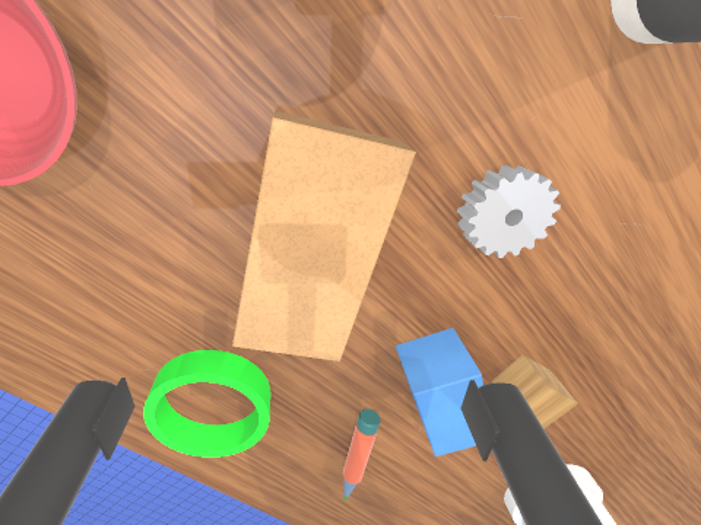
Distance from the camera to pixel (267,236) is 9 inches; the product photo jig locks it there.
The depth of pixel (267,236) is 9 inches.
